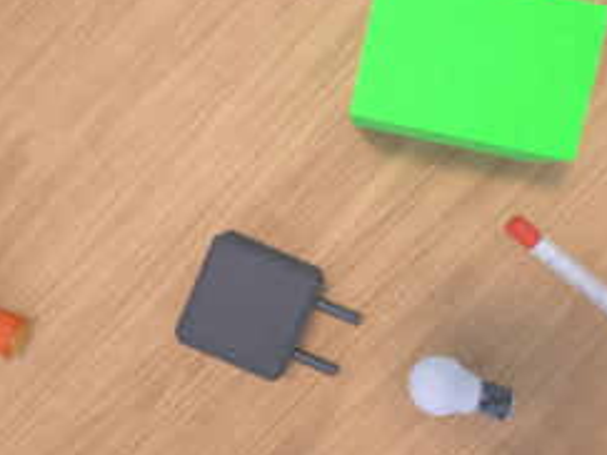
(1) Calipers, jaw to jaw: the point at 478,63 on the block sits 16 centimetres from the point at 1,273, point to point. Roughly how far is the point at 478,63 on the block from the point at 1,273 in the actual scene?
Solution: 16 centimetres
